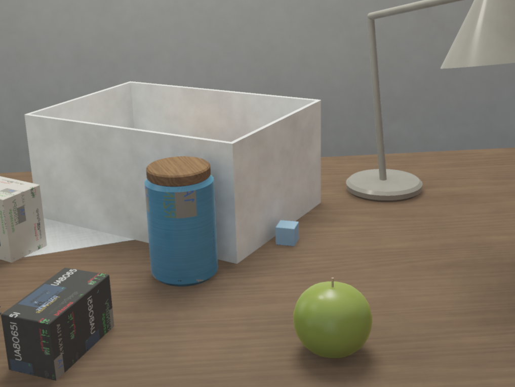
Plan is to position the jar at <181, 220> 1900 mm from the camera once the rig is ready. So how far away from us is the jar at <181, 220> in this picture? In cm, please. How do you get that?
Real size ≈ 8.7 cm
Opposite edges: (147, 224), (215, 218)
Apparent size = √((215 − 147)² + (224 − 218)²) = 68 px
Focal length ≈ 770 px
Depth = focal length × real size ÷ apparent size = 770 × 8.7 ÷ 68 = 98.5 cm
